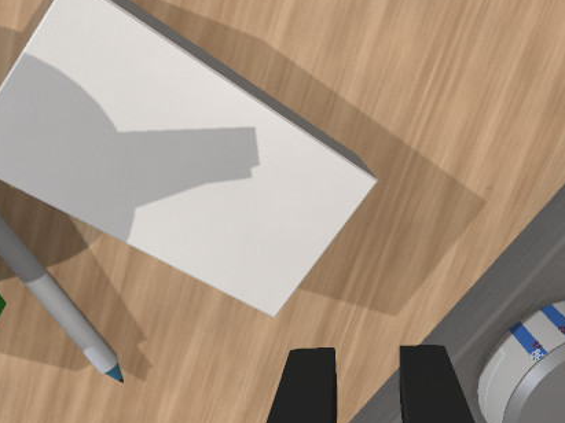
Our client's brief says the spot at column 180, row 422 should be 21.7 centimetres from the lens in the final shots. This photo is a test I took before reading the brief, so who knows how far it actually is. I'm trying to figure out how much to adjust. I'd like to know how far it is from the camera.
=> approximately 27.8 centimetres
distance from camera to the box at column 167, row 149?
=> approximately 19.7 centimetres
